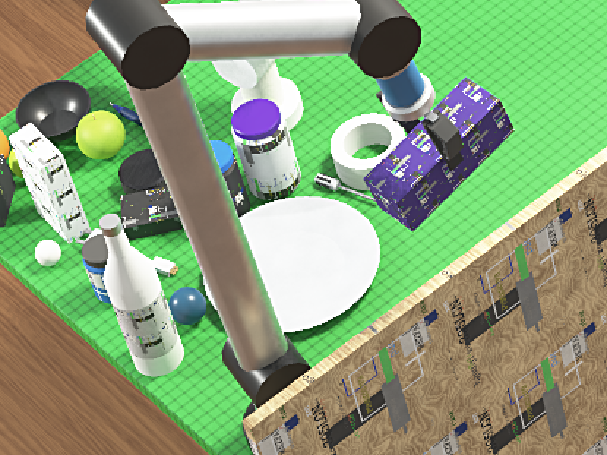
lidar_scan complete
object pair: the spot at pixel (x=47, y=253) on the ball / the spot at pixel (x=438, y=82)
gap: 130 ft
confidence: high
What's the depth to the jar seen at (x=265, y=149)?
15.7 ft.
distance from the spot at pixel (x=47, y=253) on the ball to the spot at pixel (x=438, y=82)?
About 2.2 ft, going by the photo. Is 130 ft a typo?
